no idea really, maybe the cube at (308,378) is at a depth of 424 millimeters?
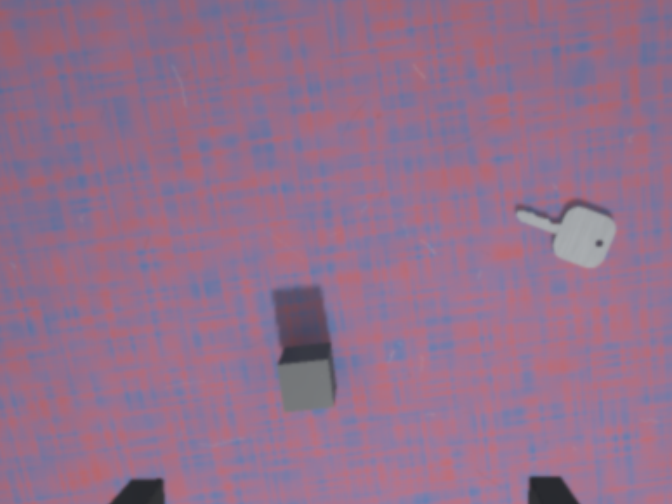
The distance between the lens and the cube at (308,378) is 284 millimeters.
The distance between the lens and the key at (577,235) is 285 millimeters.
